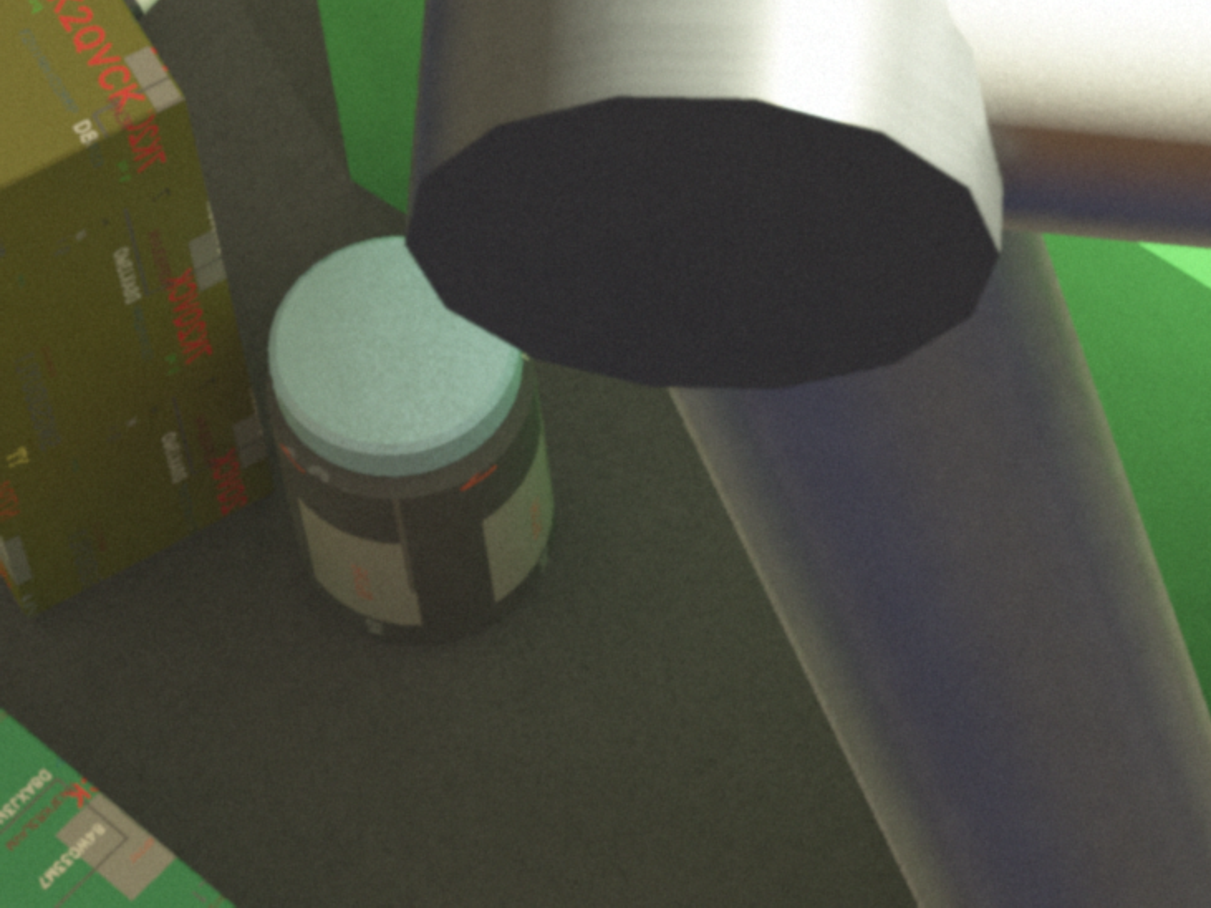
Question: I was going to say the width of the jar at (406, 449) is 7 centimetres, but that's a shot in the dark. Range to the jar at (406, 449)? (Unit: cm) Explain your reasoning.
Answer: Physical span ≈ 6.5 cm
Edge pixels: (283, 468), (540, 410)
Apparent span = √((540 − 283)² + (468 − 410)²) = 263 px
Focal length ≈ 5650 px
Depth = focal length × physical span / apparent span = 5650 × 6.5 / 263 = 139.6 cm
